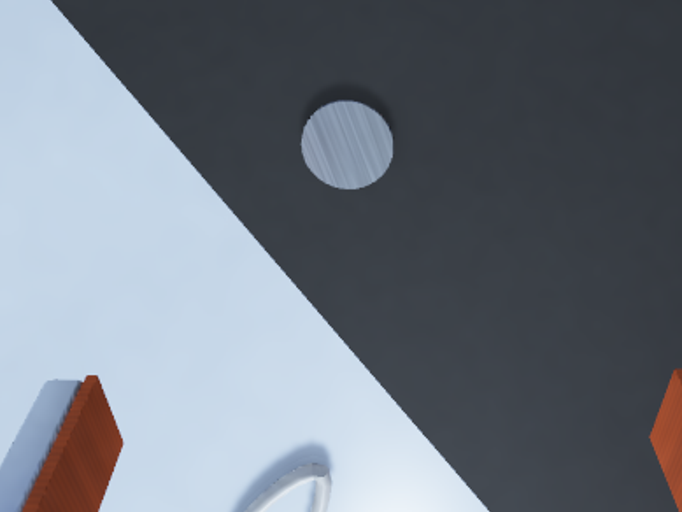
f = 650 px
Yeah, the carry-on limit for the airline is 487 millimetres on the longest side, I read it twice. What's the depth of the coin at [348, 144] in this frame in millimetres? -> 172 millimetres
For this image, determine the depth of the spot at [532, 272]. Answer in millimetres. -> 187 millimetres
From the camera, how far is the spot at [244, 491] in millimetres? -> 242 millimetres
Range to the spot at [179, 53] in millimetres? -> 167 millimetres
